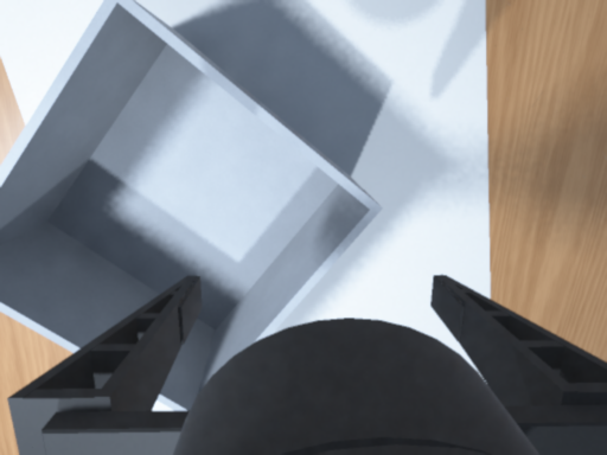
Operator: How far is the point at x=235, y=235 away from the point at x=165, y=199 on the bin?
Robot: ~2 in
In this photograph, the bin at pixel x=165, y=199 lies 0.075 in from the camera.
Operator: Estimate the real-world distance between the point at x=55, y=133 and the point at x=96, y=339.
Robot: ~5 in
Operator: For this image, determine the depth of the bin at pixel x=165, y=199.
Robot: I think there's been a mix-up: it looks like 10 in, not 0.075 in.
